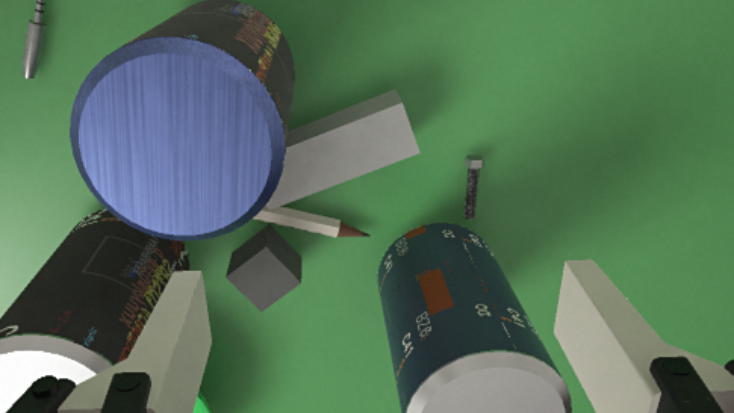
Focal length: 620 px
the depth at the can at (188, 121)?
0.185m
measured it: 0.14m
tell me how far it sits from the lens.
0.14m
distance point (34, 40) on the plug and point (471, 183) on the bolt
0.167m
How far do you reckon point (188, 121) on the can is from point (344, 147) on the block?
0.087m
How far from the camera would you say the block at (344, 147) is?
0.221m
